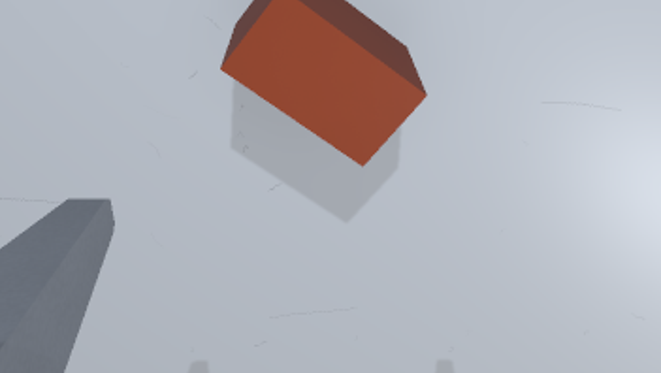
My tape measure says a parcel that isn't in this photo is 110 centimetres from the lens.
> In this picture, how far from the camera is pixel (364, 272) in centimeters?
31.4
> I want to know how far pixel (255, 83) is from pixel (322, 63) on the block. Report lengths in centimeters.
2.3
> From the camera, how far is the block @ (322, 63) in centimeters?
20.9
